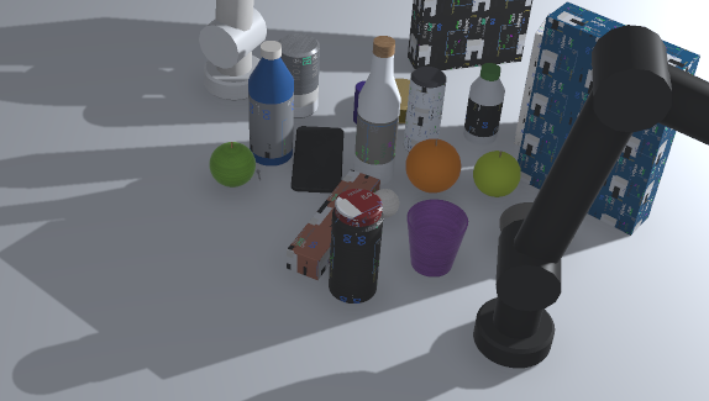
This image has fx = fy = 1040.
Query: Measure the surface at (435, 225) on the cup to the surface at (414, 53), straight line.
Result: Around 0.45m
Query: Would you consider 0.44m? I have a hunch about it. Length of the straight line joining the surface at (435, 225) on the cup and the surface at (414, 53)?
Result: Around 0.45m
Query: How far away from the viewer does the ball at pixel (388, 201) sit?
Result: Around 1.47m
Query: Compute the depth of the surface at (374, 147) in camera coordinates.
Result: Around 1.51m
